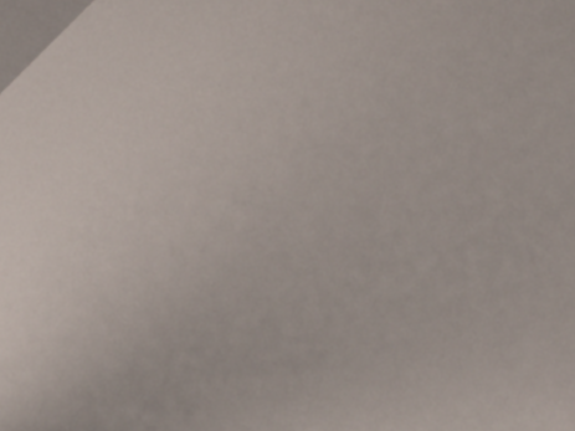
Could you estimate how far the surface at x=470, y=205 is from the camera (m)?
2.54 m
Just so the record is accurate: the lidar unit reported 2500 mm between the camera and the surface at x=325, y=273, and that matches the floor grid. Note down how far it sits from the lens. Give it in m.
2.5 m
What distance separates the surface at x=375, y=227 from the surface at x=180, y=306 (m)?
0.11 m
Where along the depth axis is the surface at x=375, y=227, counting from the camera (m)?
2.53 m
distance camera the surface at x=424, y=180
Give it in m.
2.55 m
